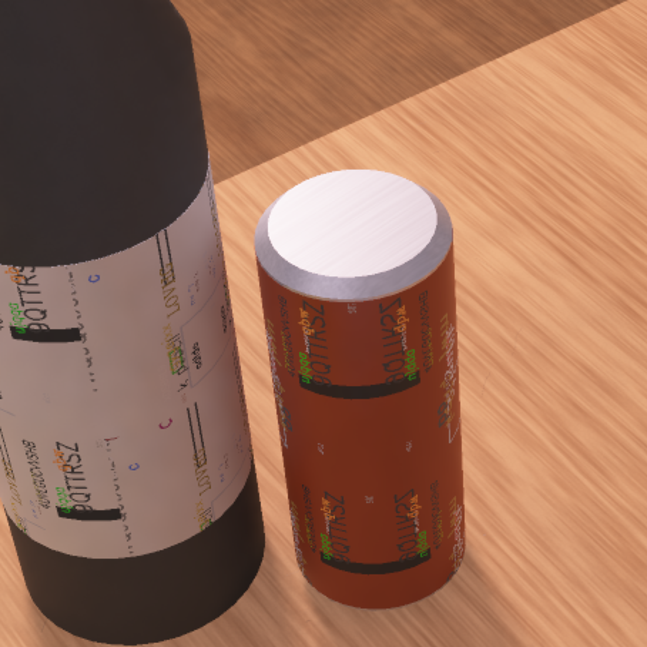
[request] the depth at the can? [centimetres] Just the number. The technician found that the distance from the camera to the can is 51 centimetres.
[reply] 51
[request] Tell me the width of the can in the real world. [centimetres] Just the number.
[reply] 5.1
